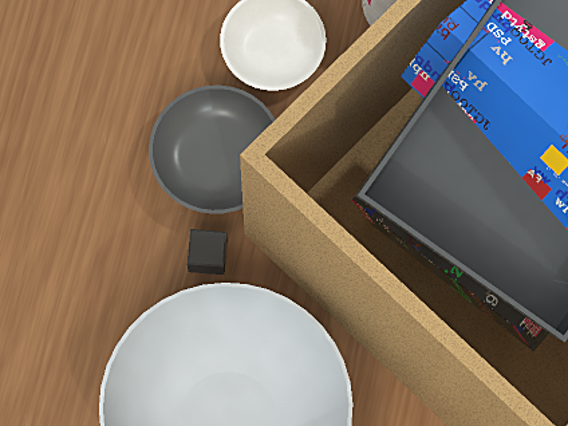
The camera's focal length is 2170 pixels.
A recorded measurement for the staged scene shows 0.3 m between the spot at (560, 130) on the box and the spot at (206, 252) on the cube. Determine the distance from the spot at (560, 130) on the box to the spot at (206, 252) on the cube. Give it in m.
0.3 m
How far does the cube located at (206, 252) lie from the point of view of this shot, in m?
1.6 m
